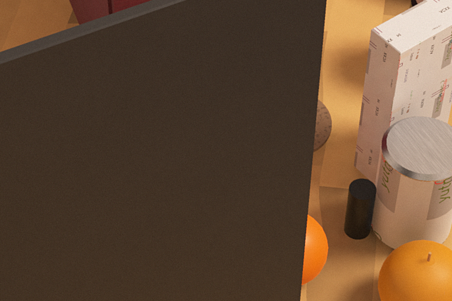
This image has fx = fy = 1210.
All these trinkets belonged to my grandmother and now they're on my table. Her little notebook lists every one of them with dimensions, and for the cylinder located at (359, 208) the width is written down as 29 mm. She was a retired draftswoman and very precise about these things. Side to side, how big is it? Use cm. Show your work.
Actual size = 2.9 cm (your figure)
Answer: 2.9 cm
